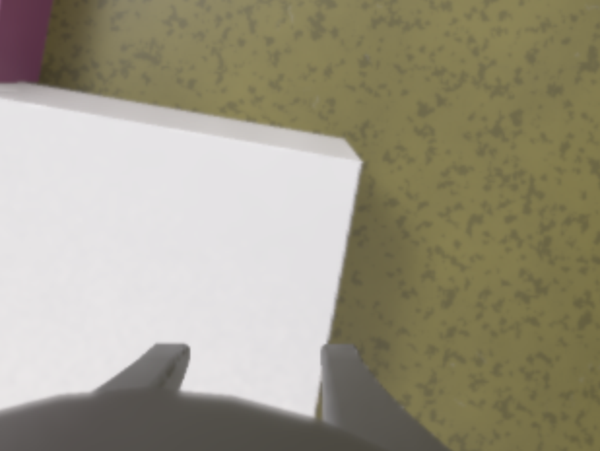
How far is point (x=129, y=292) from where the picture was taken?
26.8 centimetres
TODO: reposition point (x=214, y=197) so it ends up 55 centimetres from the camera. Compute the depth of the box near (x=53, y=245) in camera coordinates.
26.5 centimetres
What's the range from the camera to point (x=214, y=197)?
26.3 centimetres
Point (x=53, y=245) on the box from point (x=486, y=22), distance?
19.4 centimetres
